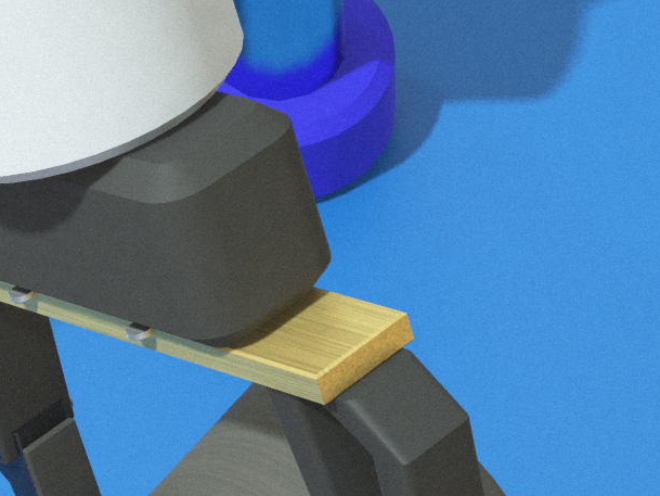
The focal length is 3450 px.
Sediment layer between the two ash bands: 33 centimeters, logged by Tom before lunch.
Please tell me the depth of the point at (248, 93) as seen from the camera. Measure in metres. 0.999 m
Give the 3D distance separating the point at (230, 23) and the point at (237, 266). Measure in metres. 0.044 m
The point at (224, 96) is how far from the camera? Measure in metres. 0.589 m
